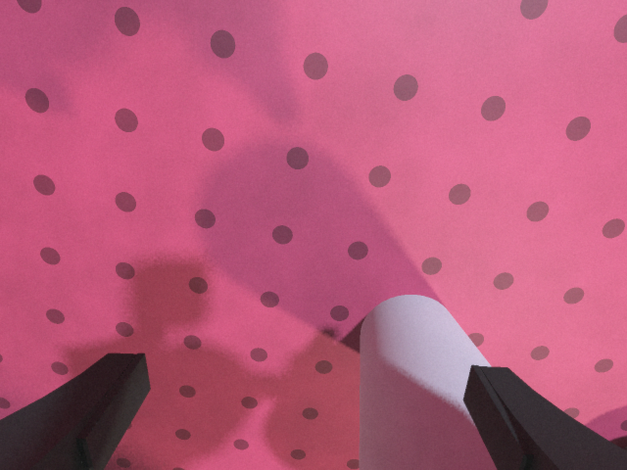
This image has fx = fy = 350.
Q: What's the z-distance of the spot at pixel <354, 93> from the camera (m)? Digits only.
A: 0.151
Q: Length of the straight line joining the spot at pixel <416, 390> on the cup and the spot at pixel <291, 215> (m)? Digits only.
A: 0.094
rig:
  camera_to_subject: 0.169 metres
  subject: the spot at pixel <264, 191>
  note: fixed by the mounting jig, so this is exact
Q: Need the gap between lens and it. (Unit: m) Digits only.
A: 0.169
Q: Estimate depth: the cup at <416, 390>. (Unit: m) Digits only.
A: 0.124
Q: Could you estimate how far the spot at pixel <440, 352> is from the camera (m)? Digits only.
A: 0.14
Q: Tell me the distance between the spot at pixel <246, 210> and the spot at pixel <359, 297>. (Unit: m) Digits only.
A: 0.076
